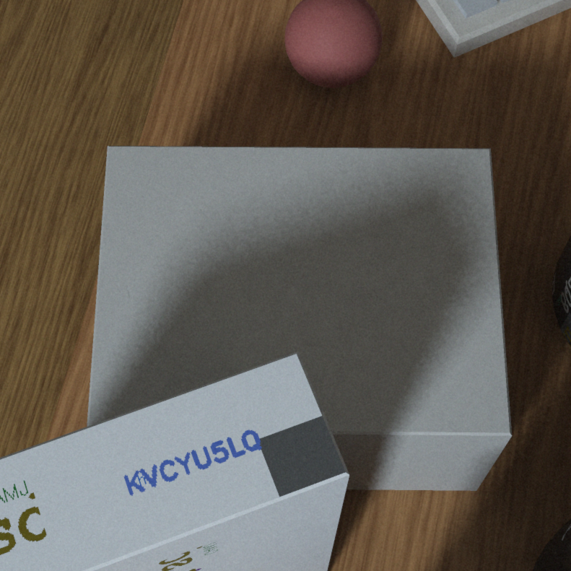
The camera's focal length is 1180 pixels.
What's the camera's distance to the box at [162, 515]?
29.9 centimeters.

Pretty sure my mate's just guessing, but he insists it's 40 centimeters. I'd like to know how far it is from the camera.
29.9 centimeters.

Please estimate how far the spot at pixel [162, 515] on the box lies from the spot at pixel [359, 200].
16.7 centimeters.

